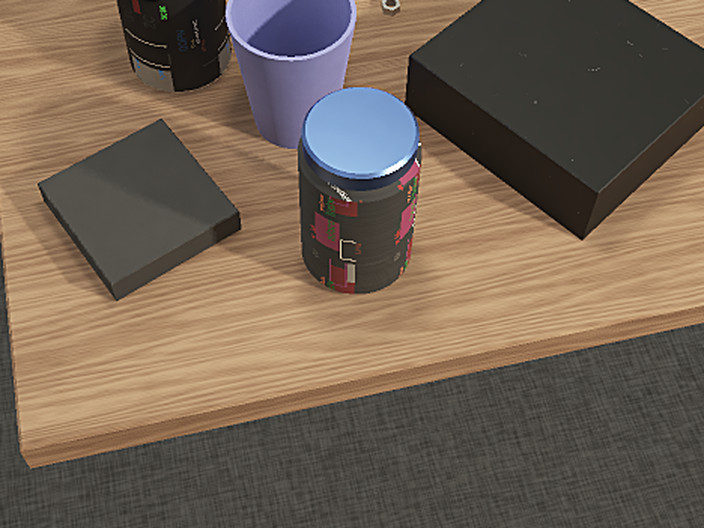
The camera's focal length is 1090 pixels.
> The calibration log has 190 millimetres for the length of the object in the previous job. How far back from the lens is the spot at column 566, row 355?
About 1601 millimetres
